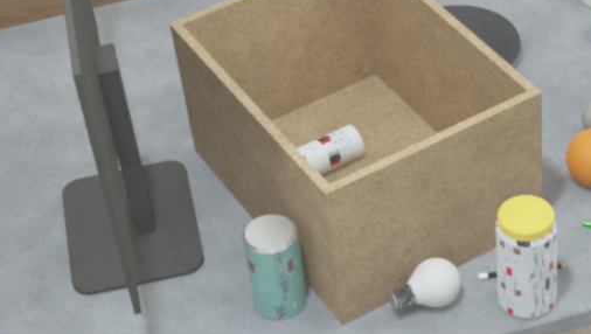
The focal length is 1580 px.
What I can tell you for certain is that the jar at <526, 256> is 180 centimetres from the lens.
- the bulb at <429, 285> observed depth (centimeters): 187
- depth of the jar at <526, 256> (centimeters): 180
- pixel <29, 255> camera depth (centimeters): 205
